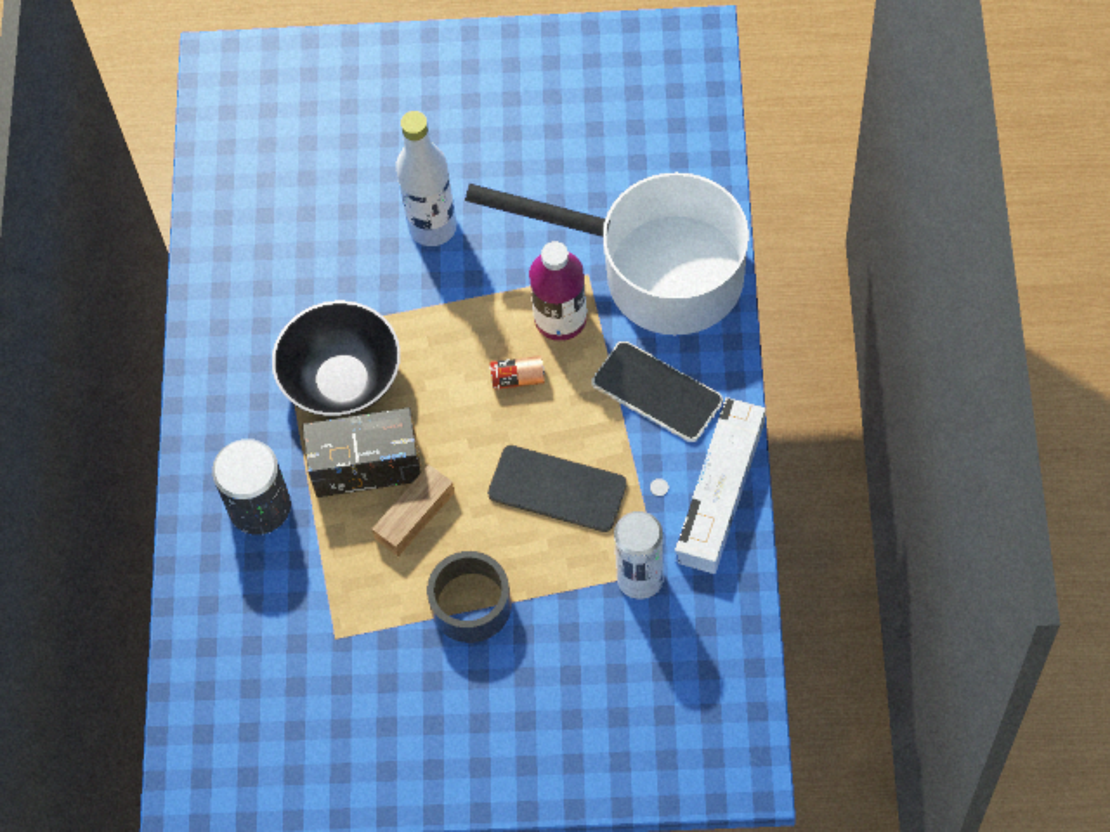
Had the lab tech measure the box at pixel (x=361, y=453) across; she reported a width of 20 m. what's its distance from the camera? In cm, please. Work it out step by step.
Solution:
20 m can't be right, so I'll go by the picture.
Physical size ≈ 8.7 cm
Edges: (356, 417), (367, 489)
Apparent size = √((367 - 356)² + (489 - 417)²) = 73 px
Focal length ≈ 2400 px
Distance = focal length · physical size / apparent size = 2400 · 8.7 / 73 = 286.0 cm
